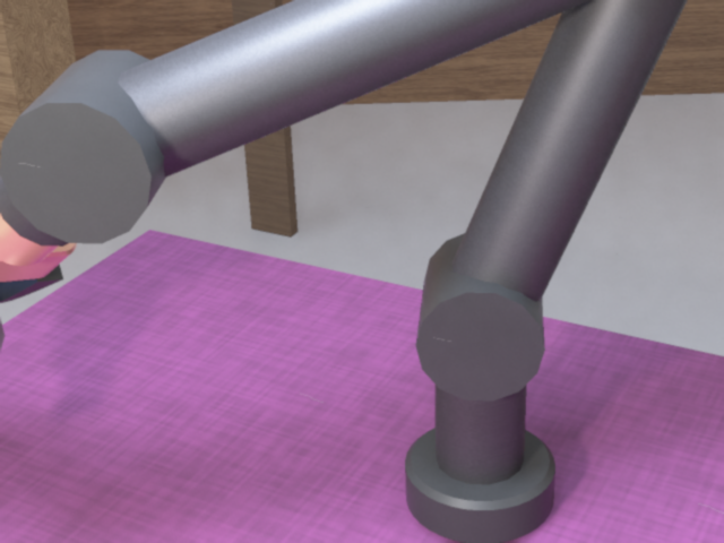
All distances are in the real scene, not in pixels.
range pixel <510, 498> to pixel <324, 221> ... 246 centimeters
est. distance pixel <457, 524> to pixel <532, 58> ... 330 centimeters
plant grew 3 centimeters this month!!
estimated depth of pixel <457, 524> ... 77 centimeters
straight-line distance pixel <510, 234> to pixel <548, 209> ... 3 centimeters
